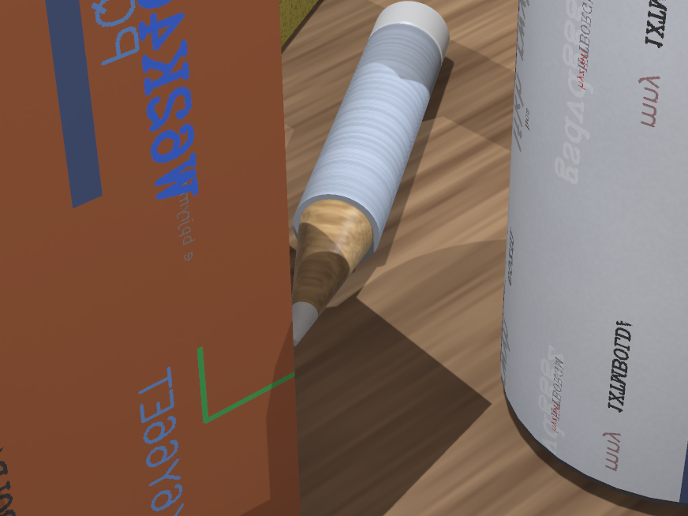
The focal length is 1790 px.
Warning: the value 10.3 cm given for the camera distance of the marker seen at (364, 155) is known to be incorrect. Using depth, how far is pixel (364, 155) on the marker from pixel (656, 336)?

9.5 cm

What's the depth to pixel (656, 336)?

27.3 cm

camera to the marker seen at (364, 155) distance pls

35.1 cm

